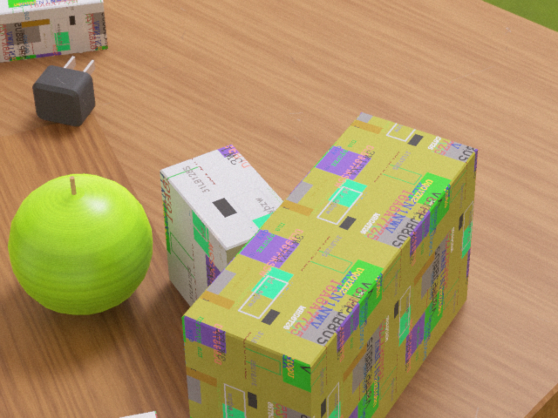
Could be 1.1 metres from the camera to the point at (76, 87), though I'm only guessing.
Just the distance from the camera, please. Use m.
0.926 metres.

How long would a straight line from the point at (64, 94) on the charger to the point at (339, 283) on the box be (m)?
0.296 metres.

